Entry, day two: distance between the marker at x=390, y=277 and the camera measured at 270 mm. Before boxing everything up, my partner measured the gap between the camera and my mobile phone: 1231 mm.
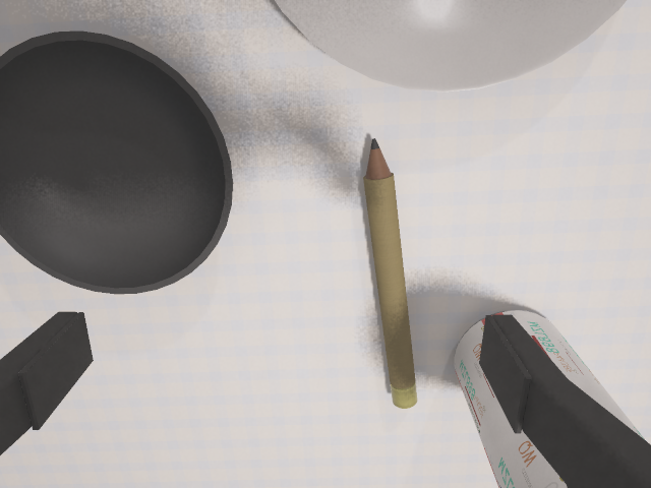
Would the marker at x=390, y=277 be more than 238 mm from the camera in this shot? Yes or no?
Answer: Yes.
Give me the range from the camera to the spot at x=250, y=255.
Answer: Seen from the camera, the spot at x=250, y=255 lies at a depth of 284 mm.
